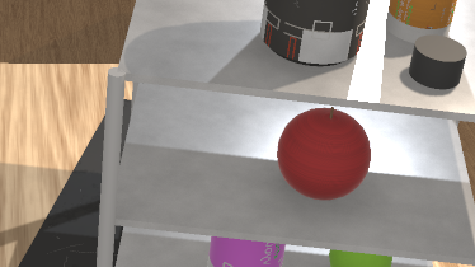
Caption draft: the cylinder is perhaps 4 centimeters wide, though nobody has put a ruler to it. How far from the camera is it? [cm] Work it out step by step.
True size: about 4.0 cm
Opposite edges: (412, 55), (462, 68)
Apparent size = sqrt((462 - 412)^2 + (68 - 55)^2) = 52 px
Focal length: about 1090 px
Distance from the camera = focal length * true size / apparent size = 1090 * 4.0 / 52 = 83.8 cm
